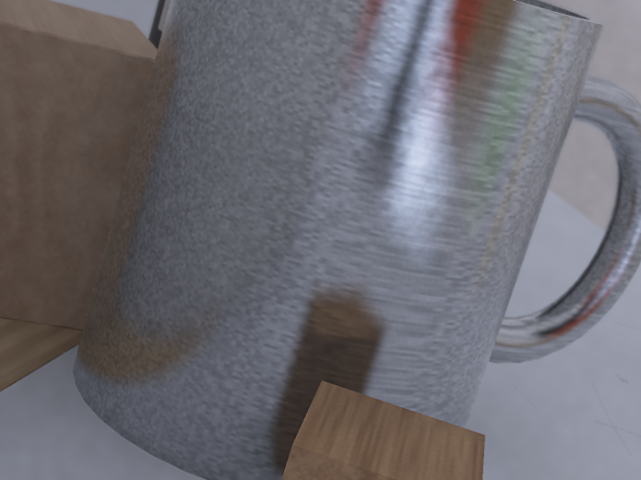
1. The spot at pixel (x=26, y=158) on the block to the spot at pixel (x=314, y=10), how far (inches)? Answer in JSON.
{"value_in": 3.1}
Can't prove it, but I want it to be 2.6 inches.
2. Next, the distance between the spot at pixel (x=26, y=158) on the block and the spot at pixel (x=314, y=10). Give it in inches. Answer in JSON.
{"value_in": 3.1}
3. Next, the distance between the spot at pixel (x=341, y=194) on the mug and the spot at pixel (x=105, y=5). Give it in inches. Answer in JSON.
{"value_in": 23.6}
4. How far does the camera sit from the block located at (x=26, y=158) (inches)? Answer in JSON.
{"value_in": 9.8}
